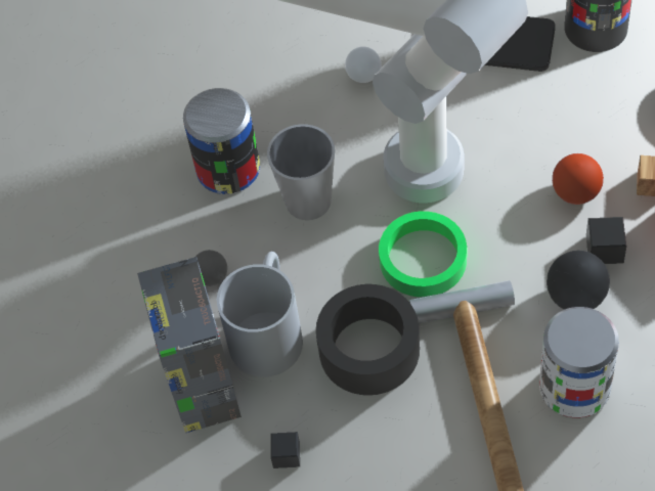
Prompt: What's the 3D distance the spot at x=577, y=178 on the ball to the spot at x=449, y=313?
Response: 0.21m

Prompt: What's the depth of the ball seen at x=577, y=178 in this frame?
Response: 1.73m

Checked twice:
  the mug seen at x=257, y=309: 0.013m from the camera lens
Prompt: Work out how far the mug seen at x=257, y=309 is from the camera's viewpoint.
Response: That 0.013m doesn't fit this picture. I'd estimate 1.72m.

